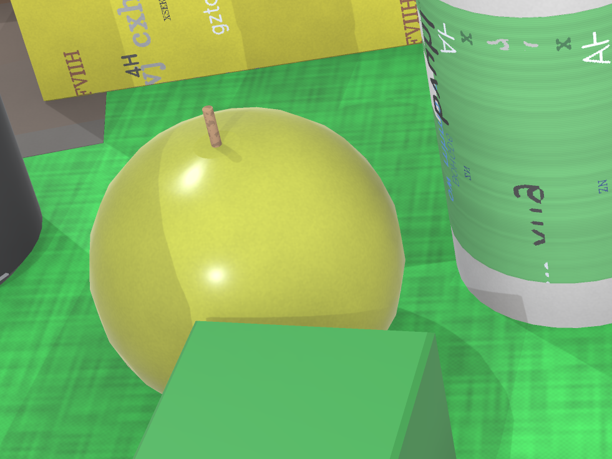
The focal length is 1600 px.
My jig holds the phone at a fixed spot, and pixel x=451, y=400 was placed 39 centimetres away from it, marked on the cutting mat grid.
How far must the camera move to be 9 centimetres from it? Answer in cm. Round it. 30
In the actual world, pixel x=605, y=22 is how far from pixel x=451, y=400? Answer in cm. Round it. 10
